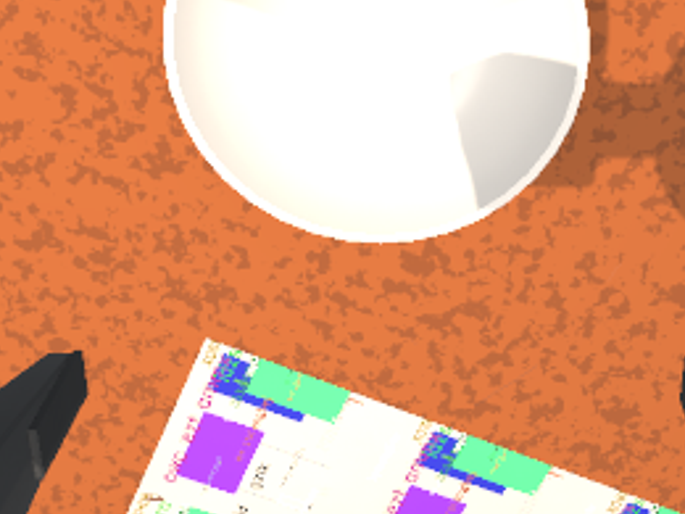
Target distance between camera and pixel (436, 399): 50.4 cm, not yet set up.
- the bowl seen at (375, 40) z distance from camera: 33.7 cm
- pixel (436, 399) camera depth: 40.9 cm
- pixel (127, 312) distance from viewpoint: 40 cm
